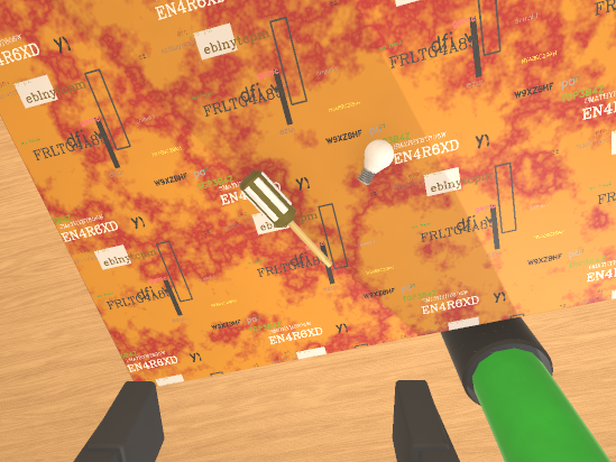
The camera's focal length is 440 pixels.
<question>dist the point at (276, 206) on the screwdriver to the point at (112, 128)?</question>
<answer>6.1 inches</answer>
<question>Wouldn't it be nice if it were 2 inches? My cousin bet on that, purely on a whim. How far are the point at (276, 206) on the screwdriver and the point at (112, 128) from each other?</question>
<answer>6.1 inches</answer>
